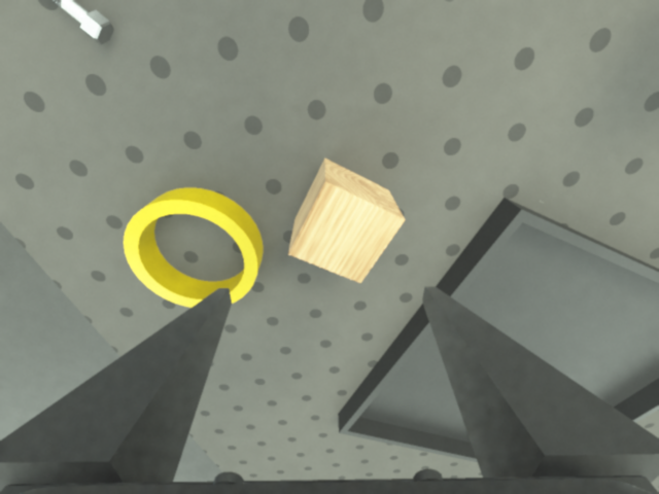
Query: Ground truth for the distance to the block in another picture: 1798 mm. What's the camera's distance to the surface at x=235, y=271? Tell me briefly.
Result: About 252 mm from the camera.
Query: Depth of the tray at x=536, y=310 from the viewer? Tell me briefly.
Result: The depth is 278 mm.
